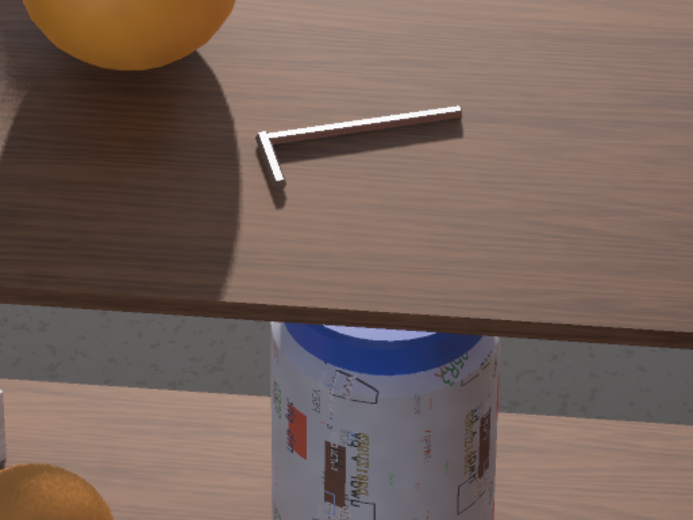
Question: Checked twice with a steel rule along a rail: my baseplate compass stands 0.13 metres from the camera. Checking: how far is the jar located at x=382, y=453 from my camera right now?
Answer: It's roughly 1.49 metres from the lens.

